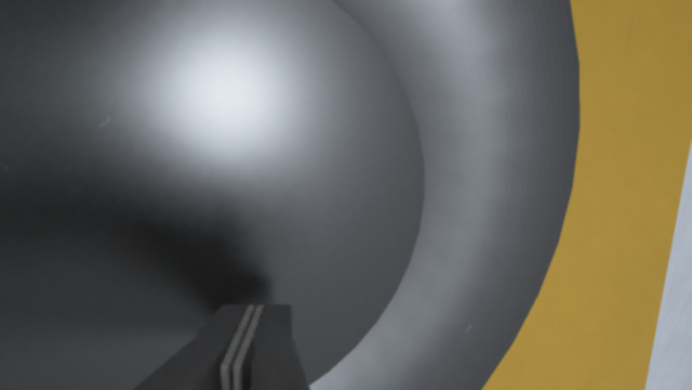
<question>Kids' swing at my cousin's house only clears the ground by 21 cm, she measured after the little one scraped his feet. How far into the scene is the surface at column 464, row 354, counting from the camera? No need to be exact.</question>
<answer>15 cm</answer>
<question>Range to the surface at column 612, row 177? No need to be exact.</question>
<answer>17 cm</answer>
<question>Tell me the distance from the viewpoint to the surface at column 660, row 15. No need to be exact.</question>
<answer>15 cm</answer>
